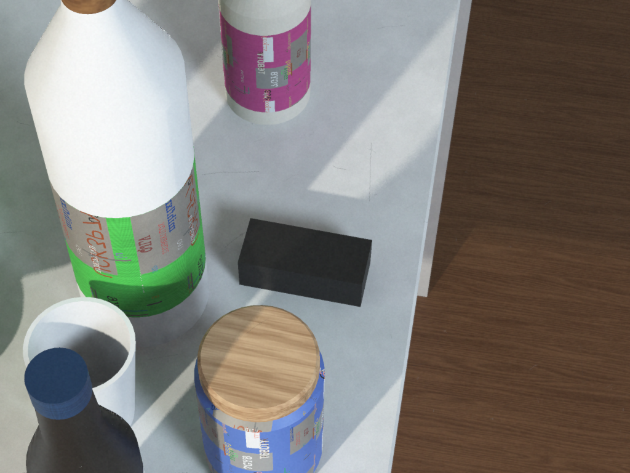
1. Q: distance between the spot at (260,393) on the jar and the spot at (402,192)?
274 millimeters
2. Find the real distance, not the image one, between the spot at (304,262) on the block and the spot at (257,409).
184 millimeters
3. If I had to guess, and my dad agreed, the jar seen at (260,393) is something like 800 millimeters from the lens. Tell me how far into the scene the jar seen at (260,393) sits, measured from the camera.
755 millimeters
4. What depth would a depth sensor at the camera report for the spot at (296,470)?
825 millimeters
